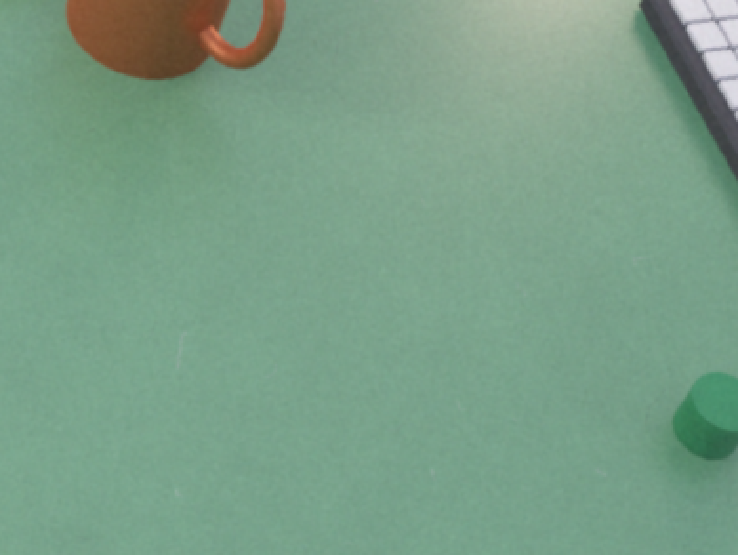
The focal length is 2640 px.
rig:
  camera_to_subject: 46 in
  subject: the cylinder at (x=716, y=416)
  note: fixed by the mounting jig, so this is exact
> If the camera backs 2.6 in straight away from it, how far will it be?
48.6 in
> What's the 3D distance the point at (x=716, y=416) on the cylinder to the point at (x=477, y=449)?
4.3 in
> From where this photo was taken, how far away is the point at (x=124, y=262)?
45.5 in
